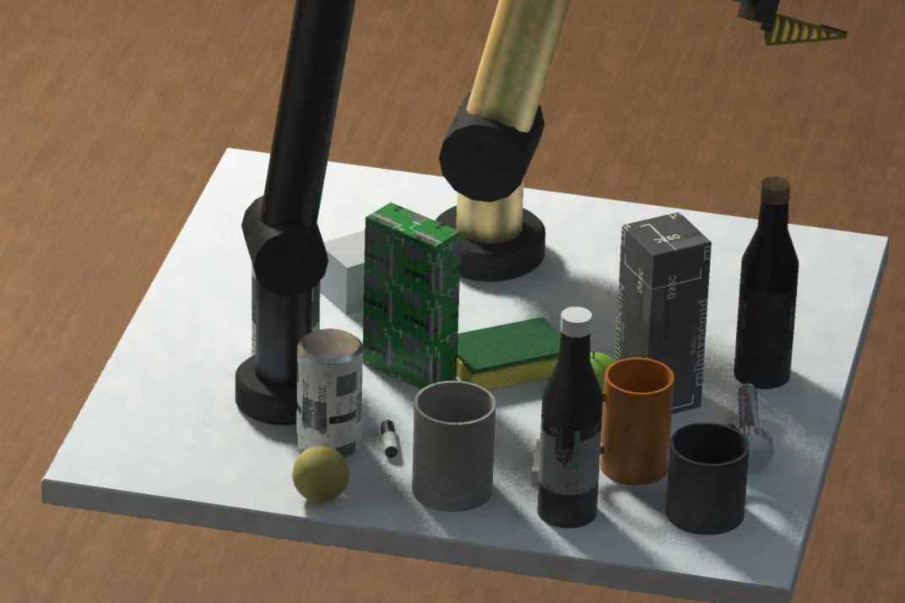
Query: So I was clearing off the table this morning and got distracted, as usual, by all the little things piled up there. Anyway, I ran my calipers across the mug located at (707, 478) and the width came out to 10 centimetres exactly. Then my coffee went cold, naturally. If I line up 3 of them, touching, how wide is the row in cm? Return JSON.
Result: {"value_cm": 30}
